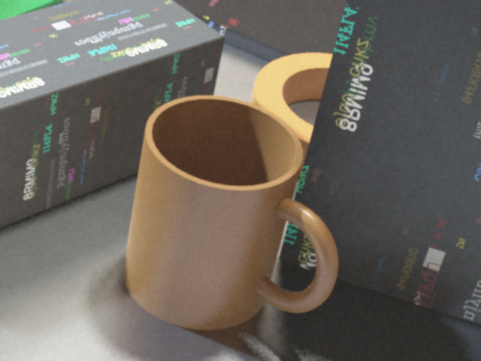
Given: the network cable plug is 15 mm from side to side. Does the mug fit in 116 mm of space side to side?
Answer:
yes
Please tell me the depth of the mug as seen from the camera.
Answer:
Maybe 534 mm.
